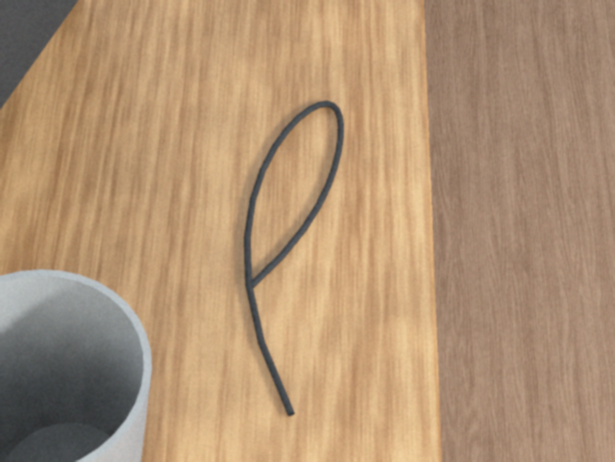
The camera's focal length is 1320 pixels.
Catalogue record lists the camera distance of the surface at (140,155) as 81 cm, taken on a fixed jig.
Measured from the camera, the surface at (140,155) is 81 cm away.
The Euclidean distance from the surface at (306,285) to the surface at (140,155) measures 13.8 cm.
